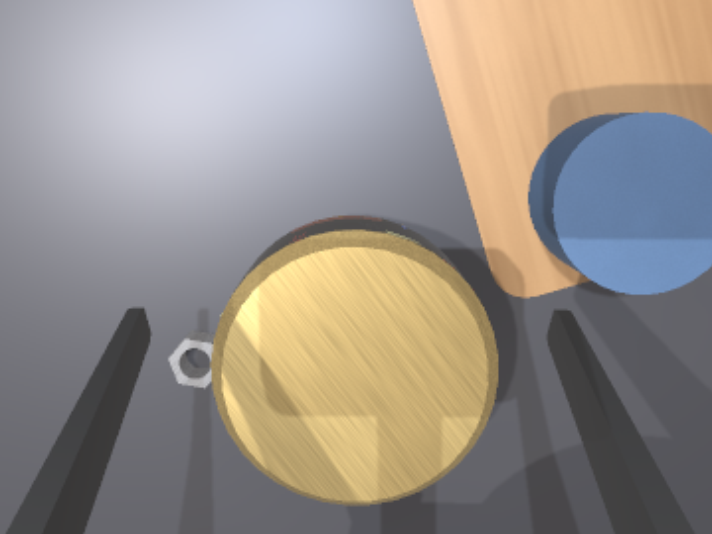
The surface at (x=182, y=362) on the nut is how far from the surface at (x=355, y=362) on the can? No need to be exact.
0.07m.
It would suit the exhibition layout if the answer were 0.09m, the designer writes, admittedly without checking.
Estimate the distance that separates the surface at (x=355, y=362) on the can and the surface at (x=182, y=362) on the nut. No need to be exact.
0.07m.
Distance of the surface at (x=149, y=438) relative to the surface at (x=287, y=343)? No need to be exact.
0.08m.
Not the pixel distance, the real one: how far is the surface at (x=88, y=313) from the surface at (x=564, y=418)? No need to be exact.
0.17m.
